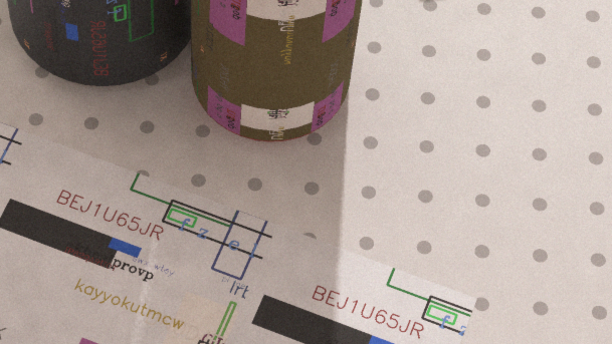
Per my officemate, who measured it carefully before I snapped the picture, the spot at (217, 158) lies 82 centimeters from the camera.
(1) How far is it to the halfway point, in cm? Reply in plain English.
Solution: Going by the figure you gave, it's 41 centimeters.
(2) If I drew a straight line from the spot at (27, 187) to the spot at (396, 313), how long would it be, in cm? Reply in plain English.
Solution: 16.6 centimeters
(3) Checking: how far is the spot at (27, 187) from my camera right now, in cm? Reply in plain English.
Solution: It's 80.8 centimeters away.
